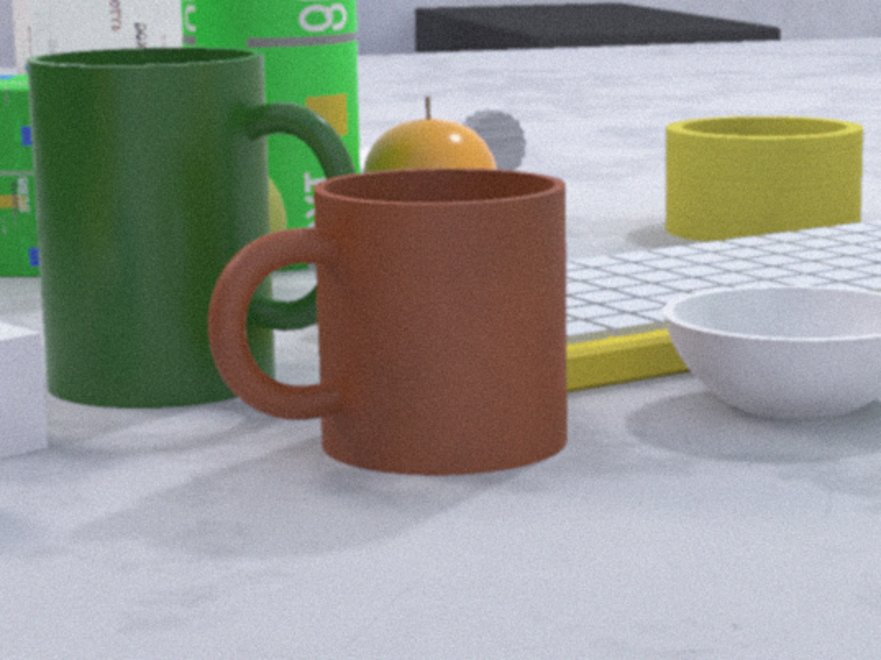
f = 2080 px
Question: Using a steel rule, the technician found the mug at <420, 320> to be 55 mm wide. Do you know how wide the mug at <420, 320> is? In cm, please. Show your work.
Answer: True span ~ 5.5 cm (given)
There's nothing to calculate: the width is 5.5 cm.
